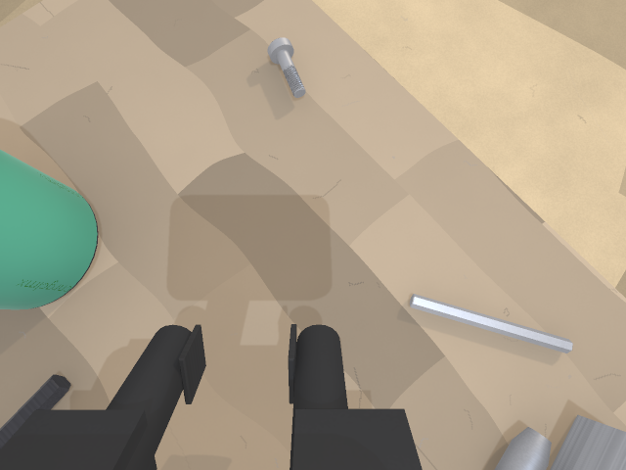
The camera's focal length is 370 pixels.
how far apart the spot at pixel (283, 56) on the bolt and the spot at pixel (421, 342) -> roughly 135 millimetres
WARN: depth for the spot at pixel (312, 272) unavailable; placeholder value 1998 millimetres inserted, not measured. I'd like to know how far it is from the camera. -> roughly 150 millimetres
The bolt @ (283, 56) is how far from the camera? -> roughly 163 millimetres
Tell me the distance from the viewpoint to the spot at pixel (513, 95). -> roughly 169 millimetres
